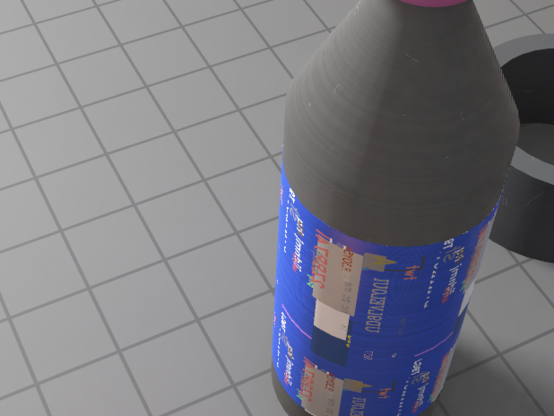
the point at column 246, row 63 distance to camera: 0.525m
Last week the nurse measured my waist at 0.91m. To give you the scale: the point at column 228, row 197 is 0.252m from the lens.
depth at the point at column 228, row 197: 0.252m
